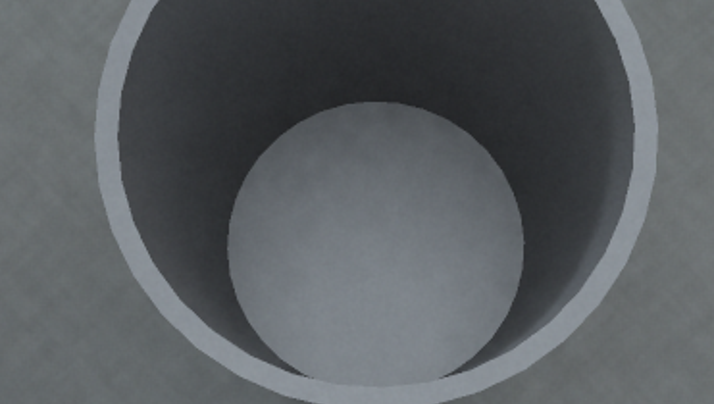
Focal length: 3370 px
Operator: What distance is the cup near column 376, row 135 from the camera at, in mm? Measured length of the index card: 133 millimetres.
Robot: 518 millimetres
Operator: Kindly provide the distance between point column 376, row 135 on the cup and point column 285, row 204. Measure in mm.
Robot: 18 millimetres
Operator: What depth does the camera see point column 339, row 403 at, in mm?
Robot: 430 millimetres
